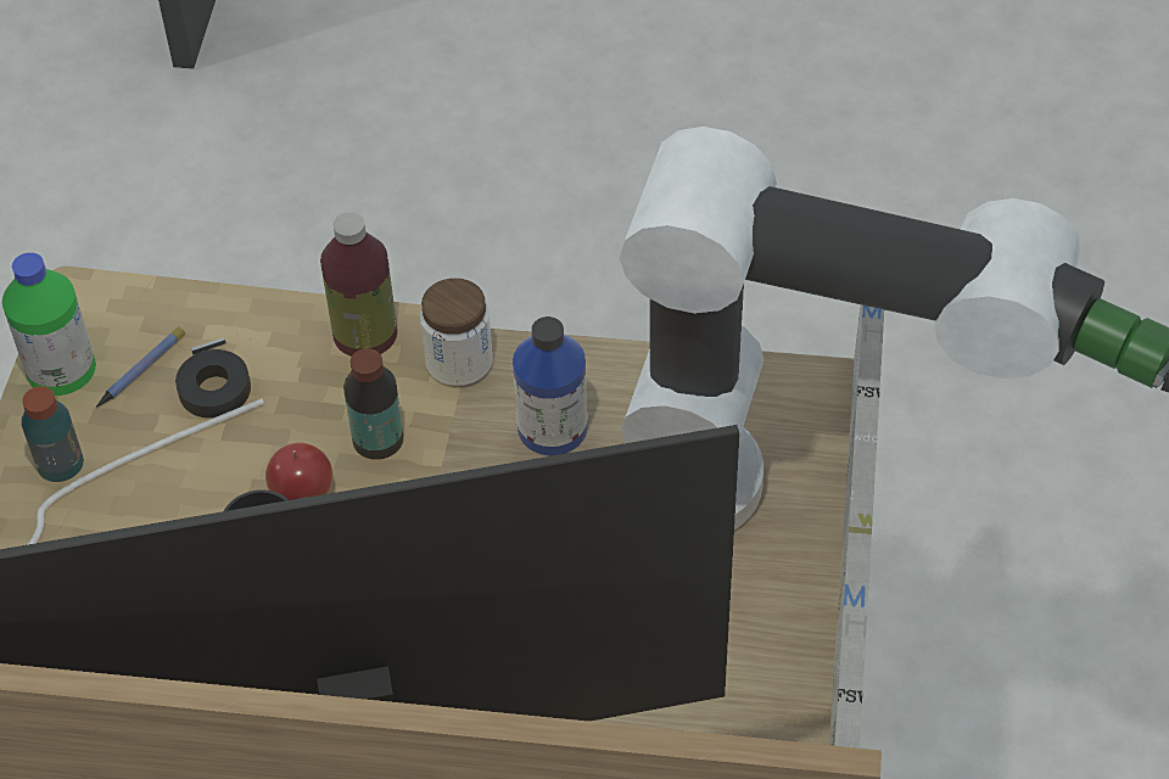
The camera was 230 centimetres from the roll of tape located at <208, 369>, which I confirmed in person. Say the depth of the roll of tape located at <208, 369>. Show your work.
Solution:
Depth: about 230.0 cm, as given
Answer: 230.0 cm
